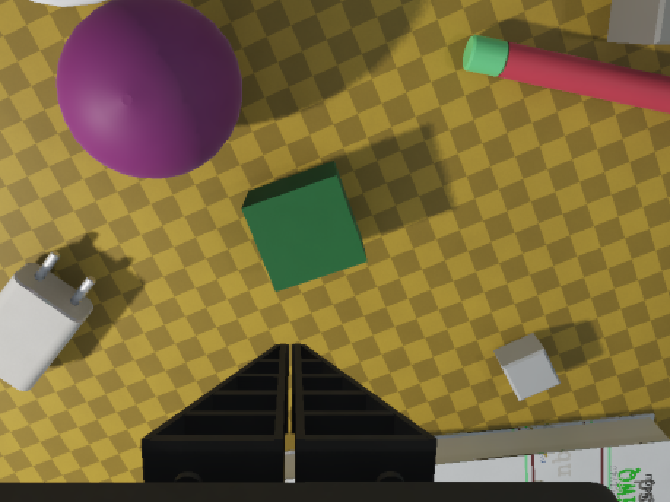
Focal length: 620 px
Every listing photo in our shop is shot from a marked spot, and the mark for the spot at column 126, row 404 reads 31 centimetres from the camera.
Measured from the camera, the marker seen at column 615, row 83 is 24.9 centimetres away.
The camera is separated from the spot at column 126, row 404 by 31 centimetres.
